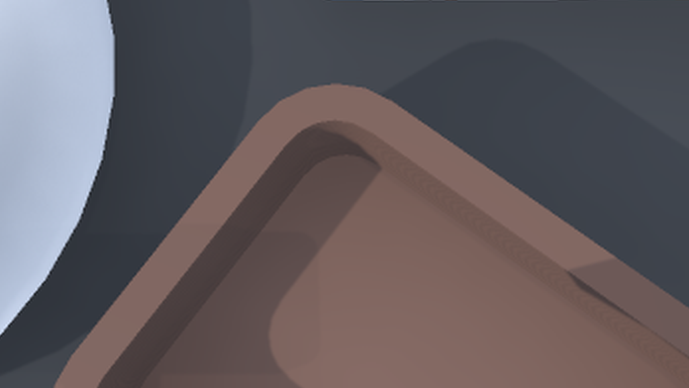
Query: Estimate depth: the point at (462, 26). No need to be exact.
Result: Depth: 19 centimeters.
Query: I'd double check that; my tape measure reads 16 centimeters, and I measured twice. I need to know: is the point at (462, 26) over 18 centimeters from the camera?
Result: no
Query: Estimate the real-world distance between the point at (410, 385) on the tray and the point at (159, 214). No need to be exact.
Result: Straight line: 6 centimeters.
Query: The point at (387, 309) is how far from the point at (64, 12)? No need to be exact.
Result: Straight line: 8 centimeters.
